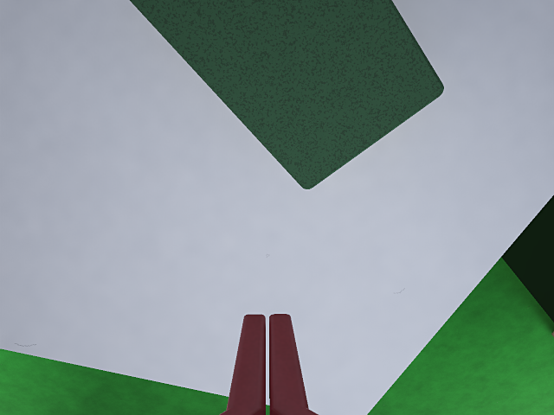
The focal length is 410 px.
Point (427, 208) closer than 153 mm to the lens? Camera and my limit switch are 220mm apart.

No

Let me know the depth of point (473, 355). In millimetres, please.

About 1435 mm

